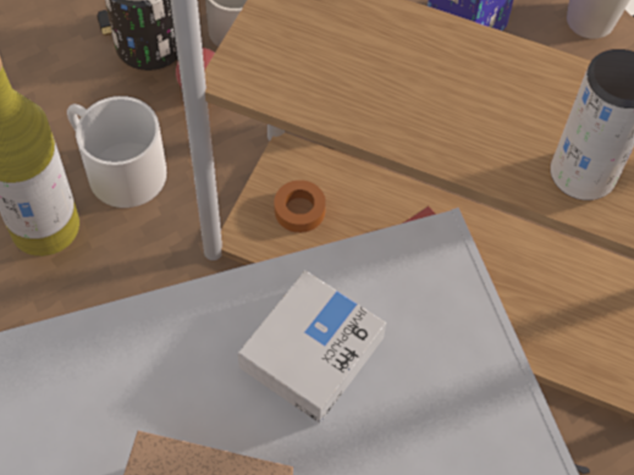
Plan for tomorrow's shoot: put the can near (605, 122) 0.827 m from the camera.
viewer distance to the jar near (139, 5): 1.209 m
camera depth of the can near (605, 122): 0.8 m
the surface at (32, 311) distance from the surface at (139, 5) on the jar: 0.354 m
